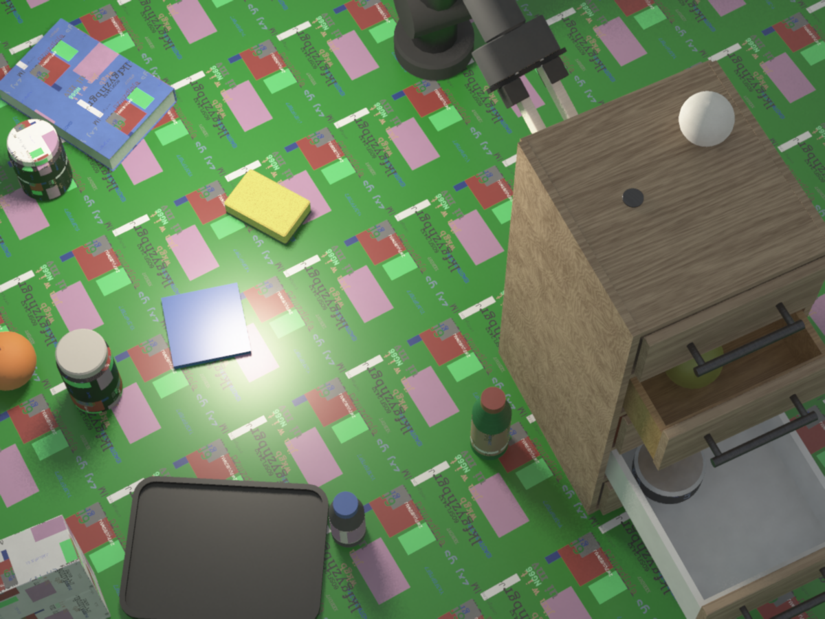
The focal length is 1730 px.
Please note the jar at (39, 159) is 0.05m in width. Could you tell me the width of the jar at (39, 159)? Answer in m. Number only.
0.05
